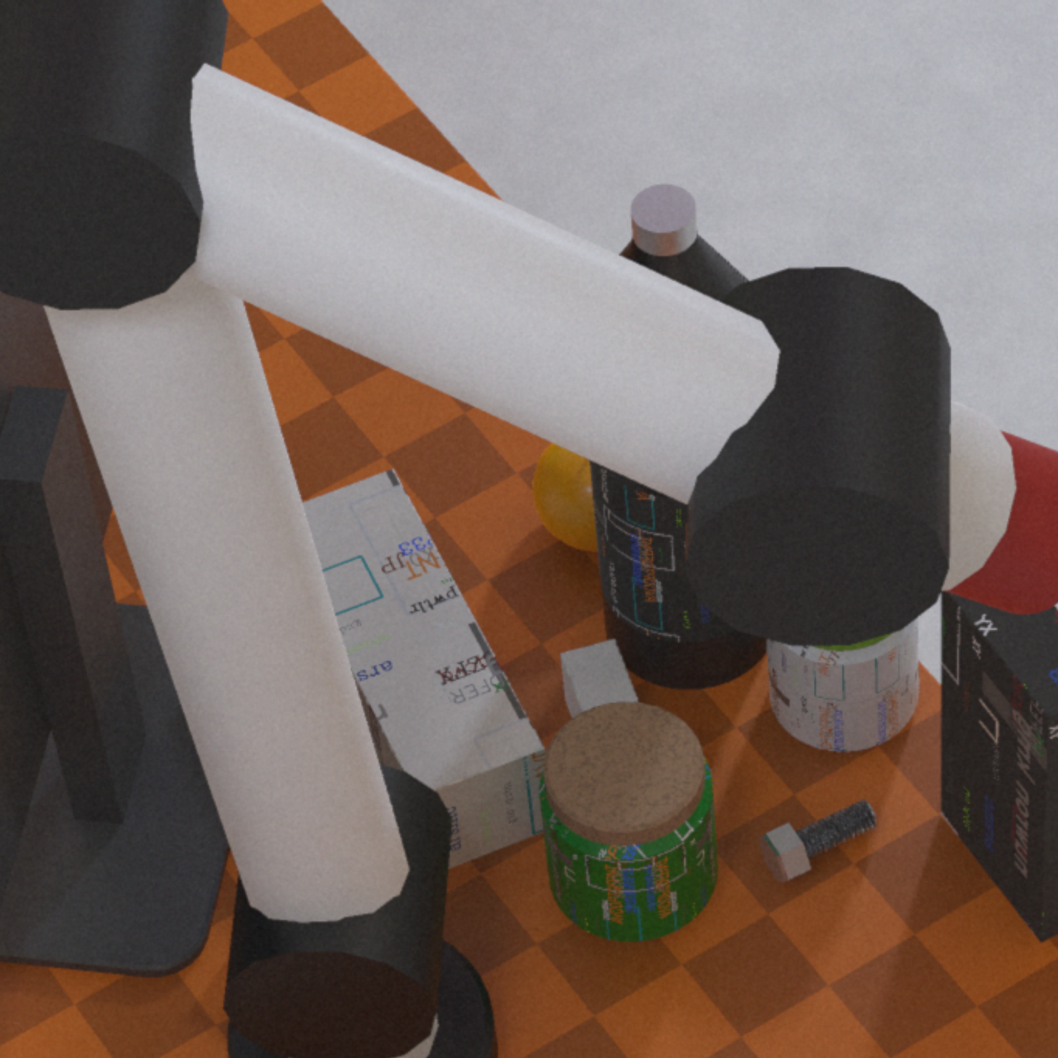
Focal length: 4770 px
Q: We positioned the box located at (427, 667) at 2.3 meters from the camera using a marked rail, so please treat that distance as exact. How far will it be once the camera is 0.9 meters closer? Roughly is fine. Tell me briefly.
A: Going by the figure you gave, it's 1.4 meters.
